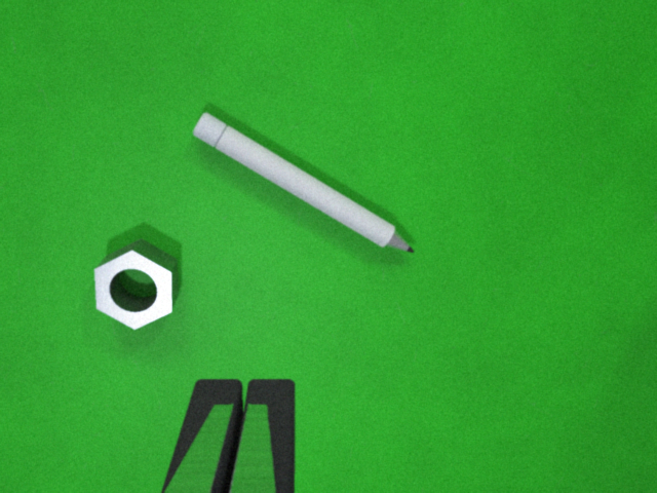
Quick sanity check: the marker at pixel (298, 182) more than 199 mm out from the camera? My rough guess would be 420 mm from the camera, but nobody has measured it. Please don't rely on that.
yes
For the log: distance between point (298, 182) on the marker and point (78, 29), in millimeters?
128 mm
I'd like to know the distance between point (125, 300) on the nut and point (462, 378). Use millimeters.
201 mm
